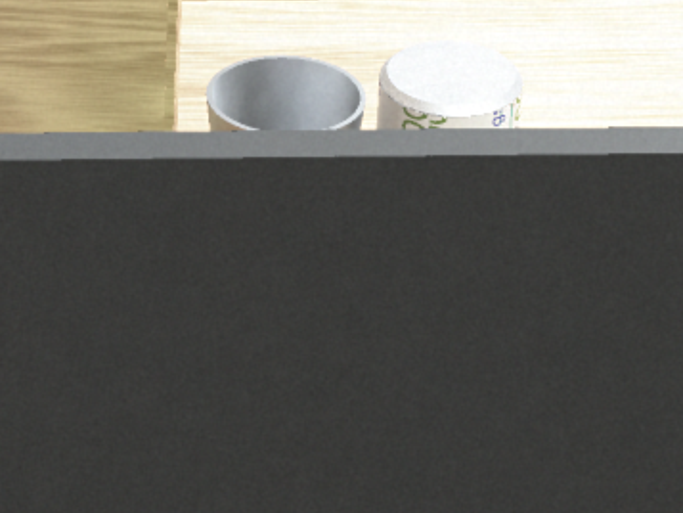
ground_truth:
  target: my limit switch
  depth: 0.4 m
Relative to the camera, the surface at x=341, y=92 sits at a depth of 3.67 m.
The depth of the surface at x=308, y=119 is 3.69 m.
